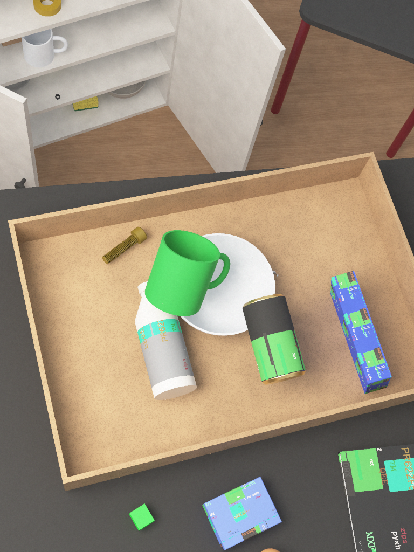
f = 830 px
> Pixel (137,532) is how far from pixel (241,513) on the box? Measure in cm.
15.1 cm.
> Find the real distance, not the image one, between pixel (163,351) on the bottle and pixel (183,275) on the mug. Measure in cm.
12.4 cm.
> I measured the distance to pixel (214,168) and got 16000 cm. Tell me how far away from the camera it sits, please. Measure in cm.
About 244.7 cm, going by the photo. Is 16000 cm a typo?
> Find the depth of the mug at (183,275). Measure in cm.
115.8 cm.
